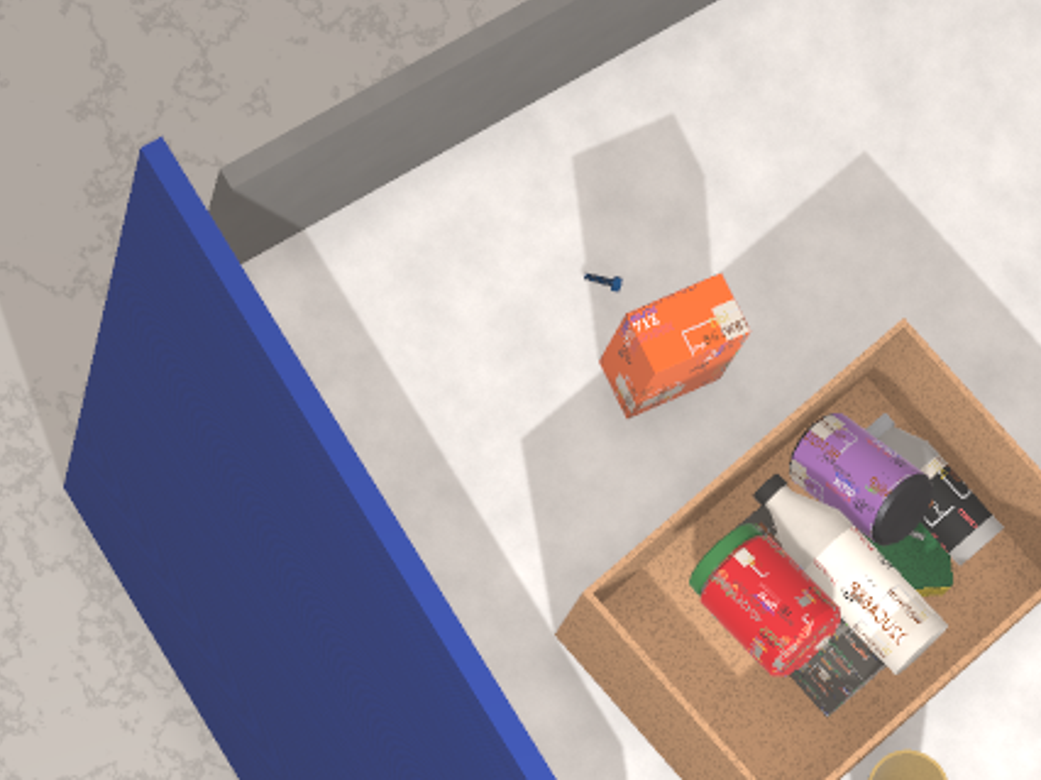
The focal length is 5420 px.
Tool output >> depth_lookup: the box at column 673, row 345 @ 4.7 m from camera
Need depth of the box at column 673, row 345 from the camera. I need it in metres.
4.7

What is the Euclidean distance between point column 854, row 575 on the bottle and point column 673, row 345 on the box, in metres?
0.25

